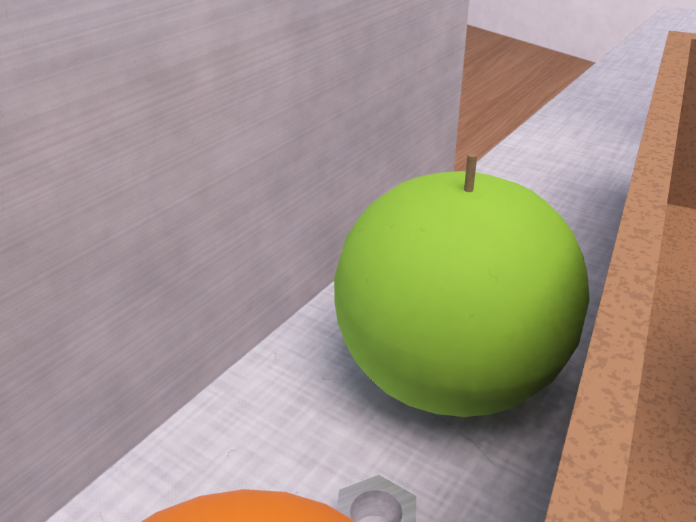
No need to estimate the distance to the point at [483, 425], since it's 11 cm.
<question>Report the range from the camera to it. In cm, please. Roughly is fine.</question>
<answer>11 cm.</answer>
